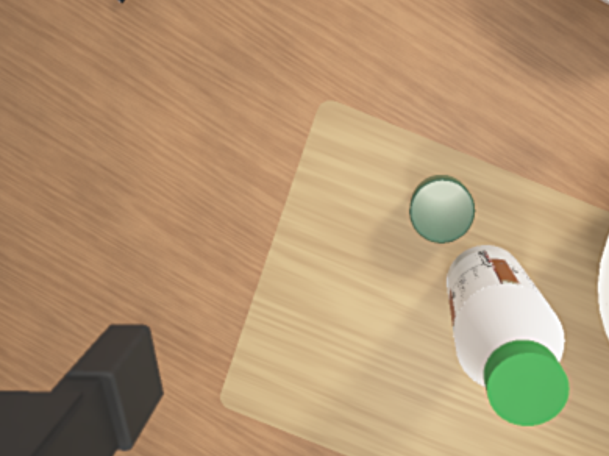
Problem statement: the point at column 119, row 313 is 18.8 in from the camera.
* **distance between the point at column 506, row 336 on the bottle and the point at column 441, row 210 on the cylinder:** 5.2 in
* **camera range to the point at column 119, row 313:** 18.8 in
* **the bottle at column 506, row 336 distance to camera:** 9.7 in
